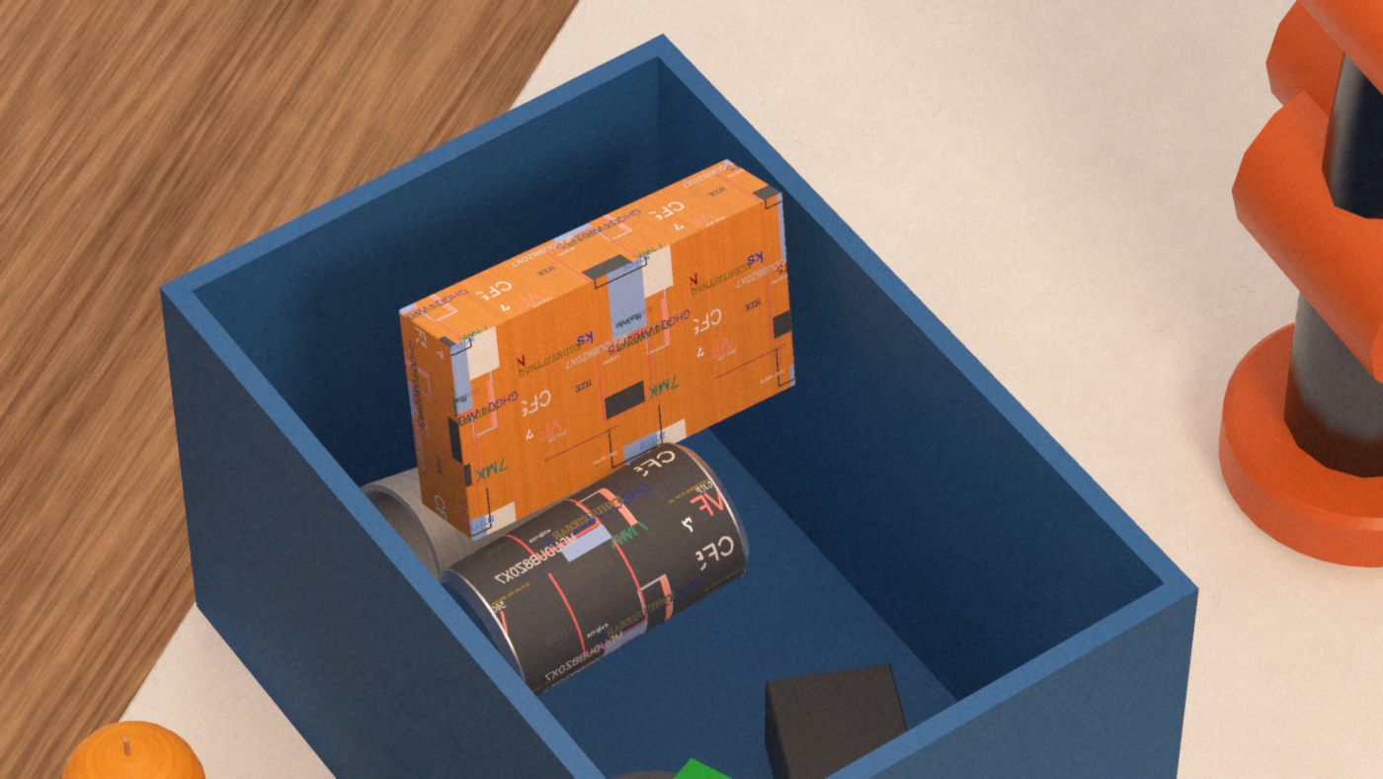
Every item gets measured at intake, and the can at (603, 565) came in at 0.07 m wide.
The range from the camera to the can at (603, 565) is 2.41 m.
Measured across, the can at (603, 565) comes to 0.07 m.
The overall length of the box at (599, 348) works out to 0.19 m.
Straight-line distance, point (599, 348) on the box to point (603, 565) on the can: 0.1 m.
